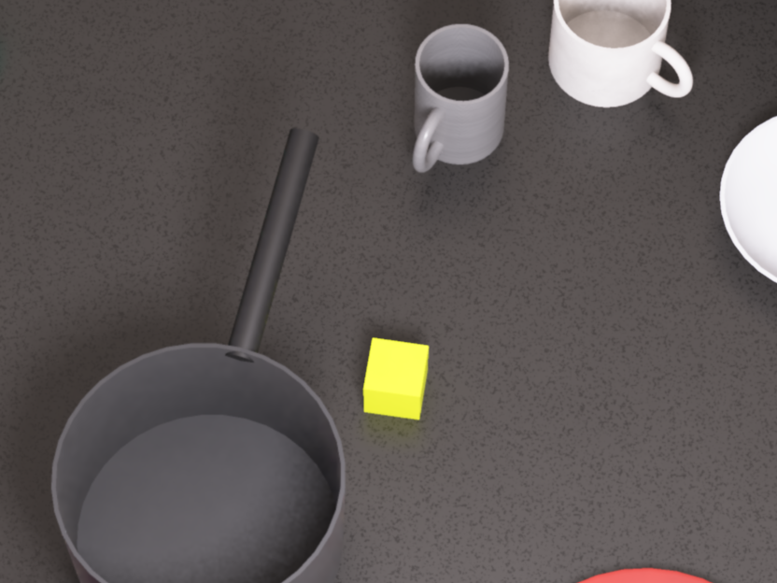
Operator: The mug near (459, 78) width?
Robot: 0.07 m.
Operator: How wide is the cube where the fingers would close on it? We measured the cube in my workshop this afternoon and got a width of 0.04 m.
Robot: 0.04 m.
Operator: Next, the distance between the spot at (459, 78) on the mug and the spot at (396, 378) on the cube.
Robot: 0.25 m.
